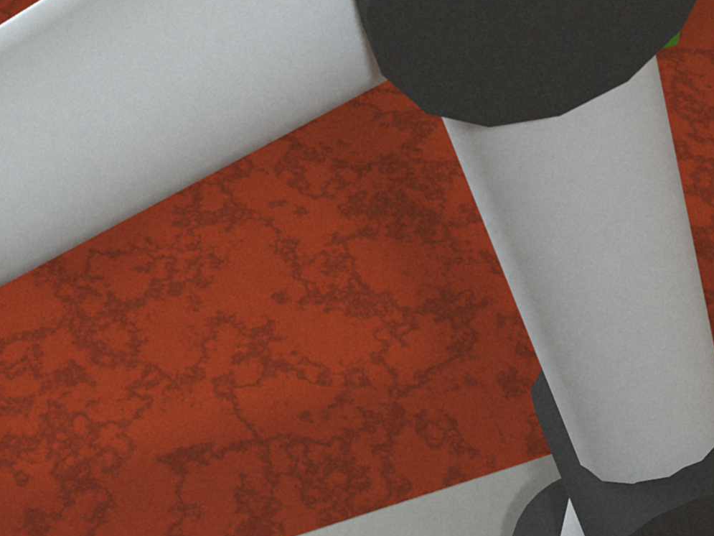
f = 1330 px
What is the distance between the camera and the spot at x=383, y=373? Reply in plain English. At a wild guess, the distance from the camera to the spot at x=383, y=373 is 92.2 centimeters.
I'd say 162 centimeters.

